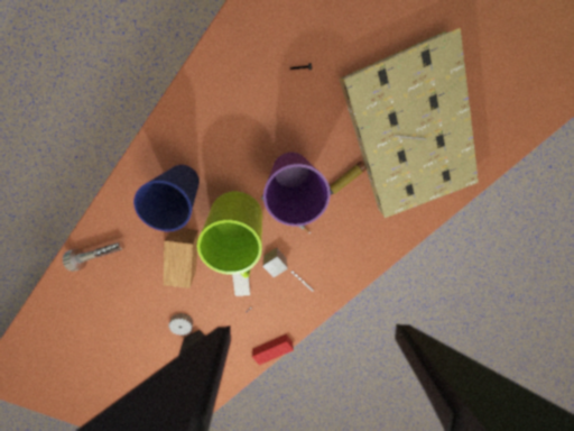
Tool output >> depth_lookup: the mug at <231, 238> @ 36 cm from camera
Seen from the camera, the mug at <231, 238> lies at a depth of 36 cm.
